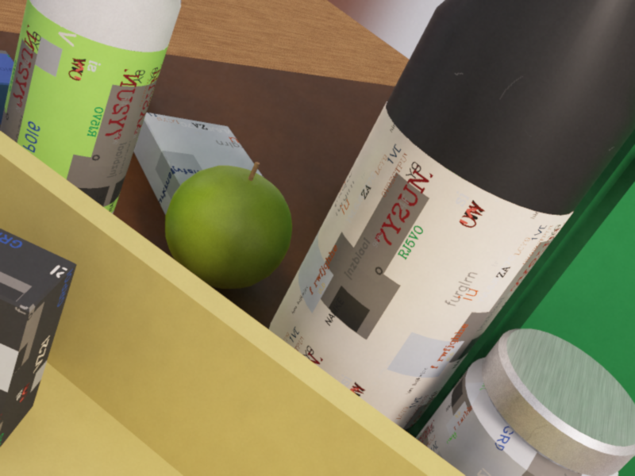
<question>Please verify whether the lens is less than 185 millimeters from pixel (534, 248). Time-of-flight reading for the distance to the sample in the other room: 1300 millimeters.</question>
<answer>No.</answer>
